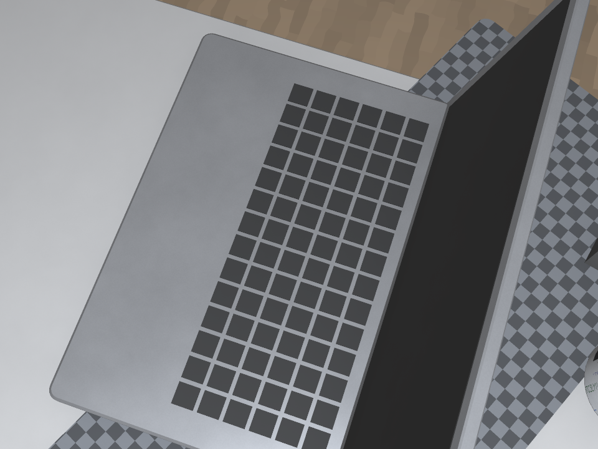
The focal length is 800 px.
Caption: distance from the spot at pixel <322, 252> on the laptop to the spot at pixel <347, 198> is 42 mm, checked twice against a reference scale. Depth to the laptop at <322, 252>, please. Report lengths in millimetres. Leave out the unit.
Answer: 527
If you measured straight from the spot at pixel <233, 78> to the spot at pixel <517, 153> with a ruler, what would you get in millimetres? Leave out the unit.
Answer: 246
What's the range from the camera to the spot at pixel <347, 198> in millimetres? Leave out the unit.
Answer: 540
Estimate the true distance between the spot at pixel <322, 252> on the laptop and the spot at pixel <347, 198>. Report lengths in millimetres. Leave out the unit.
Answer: 42
